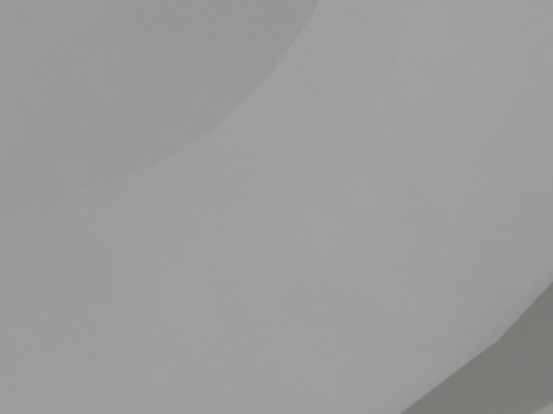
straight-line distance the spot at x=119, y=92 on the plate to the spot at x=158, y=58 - 0.9 cm
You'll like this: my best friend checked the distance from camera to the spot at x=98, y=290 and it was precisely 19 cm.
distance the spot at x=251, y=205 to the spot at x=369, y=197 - 2 cm
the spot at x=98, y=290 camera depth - 19 cm
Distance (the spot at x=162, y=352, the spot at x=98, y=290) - 1.5 cm
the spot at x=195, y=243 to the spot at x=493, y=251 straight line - 5 cm
